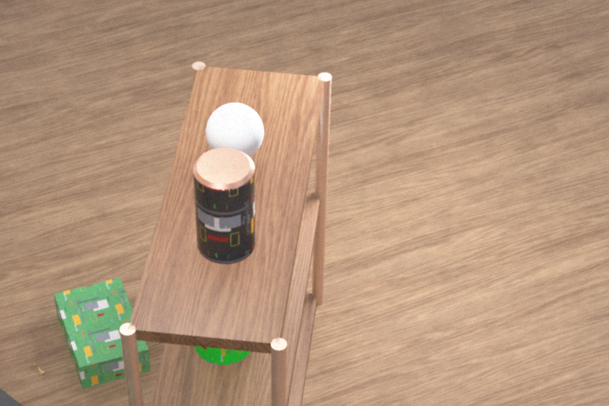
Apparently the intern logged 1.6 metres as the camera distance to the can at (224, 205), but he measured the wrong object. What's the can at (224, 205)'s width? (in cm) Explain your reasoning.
Depth ≈ 154.9 cm
Edge pixels: (195, 206), (254, 206)
Apparent span = 254 - 195 = 59 px
Focal length ≈ 1430 px
Real span = depth × apparent span / focal length = 154.9 × 59 / 1430 = 6.4 cm
